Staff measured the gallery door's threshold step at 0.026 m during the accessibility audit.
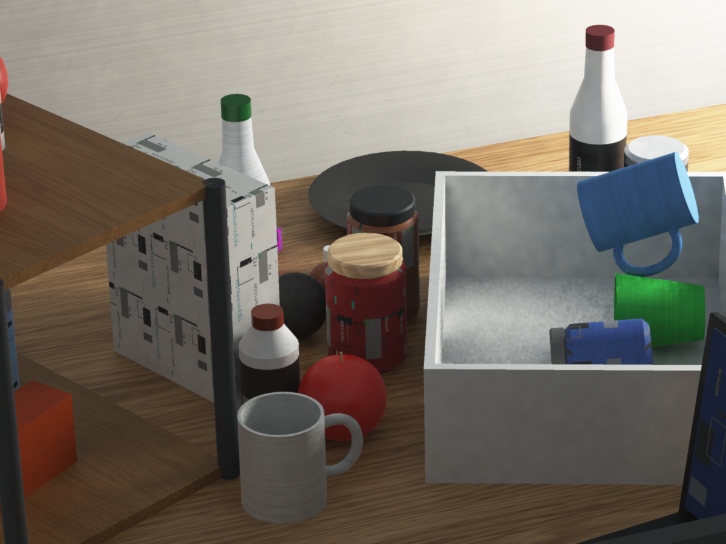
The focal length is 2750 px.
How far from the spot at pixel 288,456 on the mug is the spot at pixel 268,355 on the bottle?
Approximately 0.16 m.
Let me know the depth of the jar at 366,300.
Approximately 2.63 m.
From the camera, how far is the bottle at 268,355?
Approximately 2.55 m.
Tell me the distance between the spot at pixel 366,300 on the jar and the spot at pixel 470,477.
Approximately 0.23 m.
